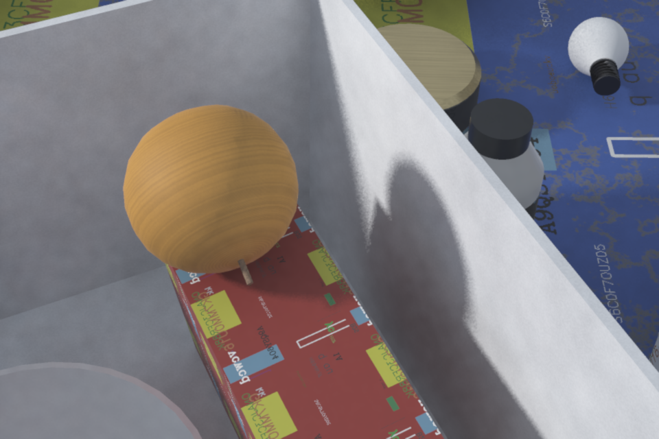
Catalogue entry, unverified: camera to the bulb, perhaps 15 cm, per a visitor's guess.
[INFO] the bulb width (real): 4 cm.
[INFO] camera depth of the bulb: 67 cm.
